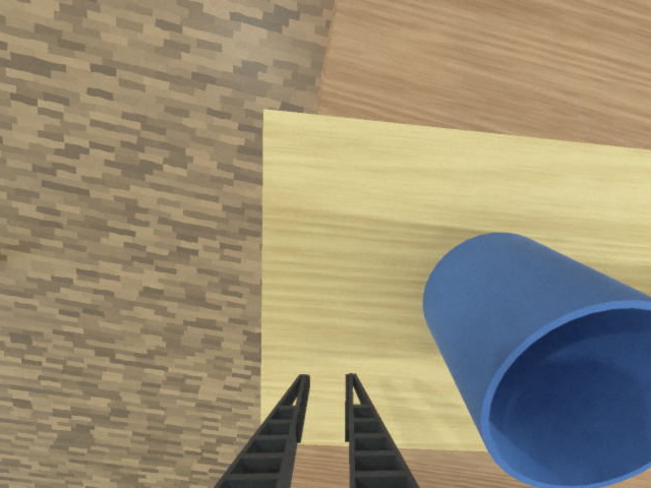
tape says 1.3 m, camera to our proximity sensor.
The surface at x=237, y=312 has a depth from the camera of 1.09 m.
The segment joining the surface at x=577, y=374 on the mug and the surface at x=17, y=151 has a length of 1.338 m.
